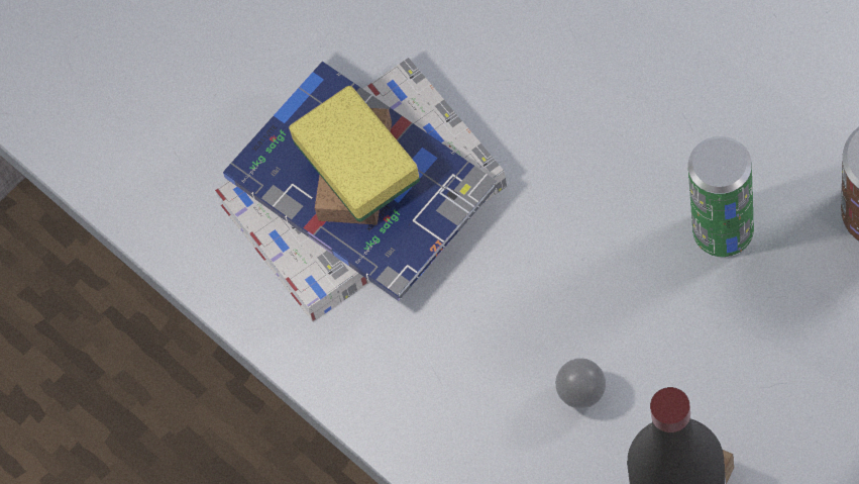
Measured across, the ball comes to 0.04 m.
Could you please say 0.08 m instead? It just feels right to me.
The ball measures 0.04 m across.
